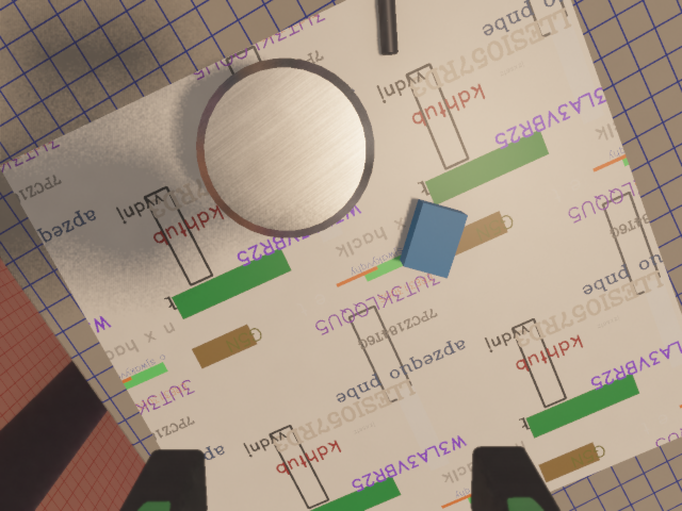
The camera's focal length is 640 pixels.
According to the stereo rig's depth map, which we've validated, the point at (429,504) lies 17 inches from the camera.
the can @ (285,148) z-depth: 10.5 inches
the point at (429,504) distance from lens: 17 inches
